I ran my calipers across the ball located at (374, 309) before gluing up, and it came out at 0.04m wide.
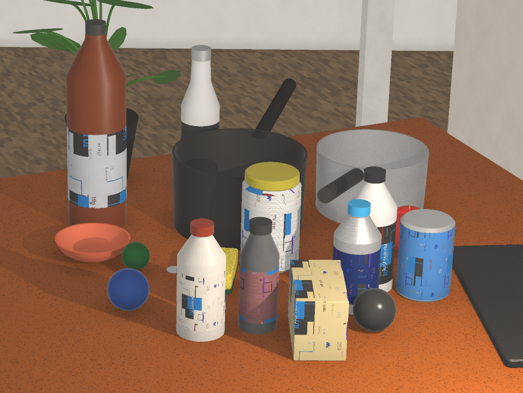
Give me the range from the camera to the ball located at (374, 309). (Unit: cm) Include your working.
Physical span = 4.0 cm (from the question)
Edge pixels: (353, 310), (395, 310)
Span in the image = 395 − 353 = 42 px
Focal length ≈ 1690 px
Distance = focal length × physical span ÷ span in the image = 1690 × 4.0 ÷ 42 = 161.0 cm
